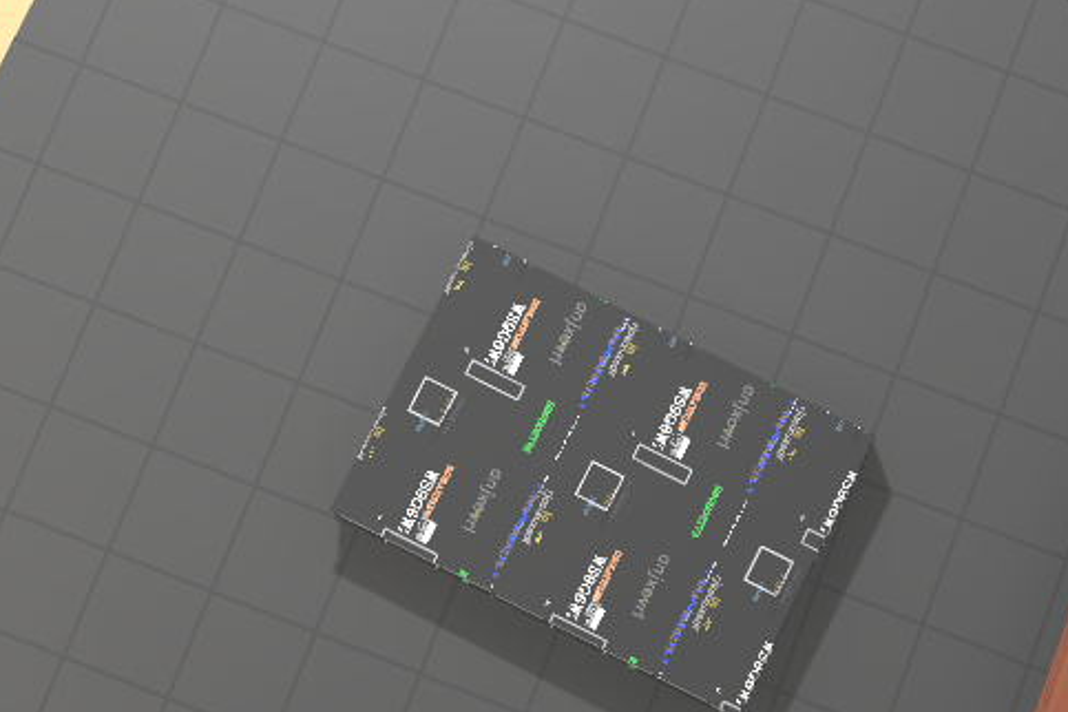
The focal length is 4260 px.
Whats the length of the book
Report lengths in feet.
Along its longest axis, the book measures 0.6 feet.
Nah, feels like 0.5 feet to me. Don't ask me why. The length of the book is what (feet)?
The true length of the book, not its pixel size, is 0.6 feet.
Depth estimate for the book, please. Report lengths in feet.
The z-distance from the camera to the book is 6.1 feet.
